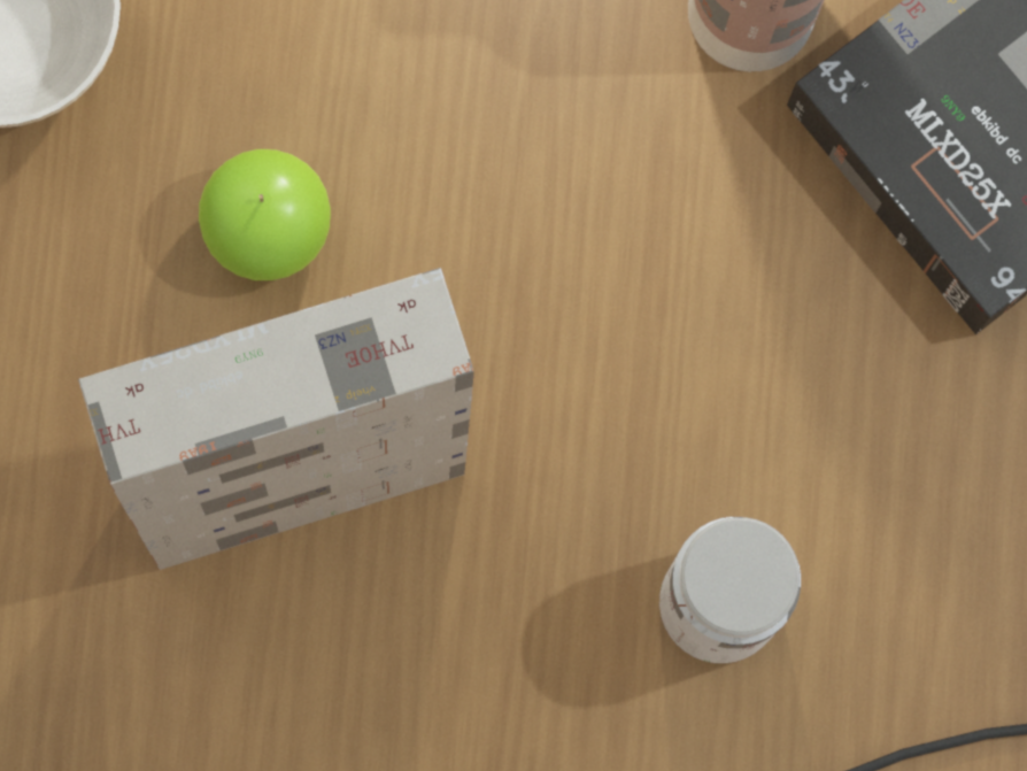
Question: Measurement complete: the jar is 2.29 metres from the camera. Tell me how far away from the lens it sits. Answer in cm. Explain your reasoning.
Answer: Distance from the camera = 229.0 cm (from the question)
Answer: 229.0 cm
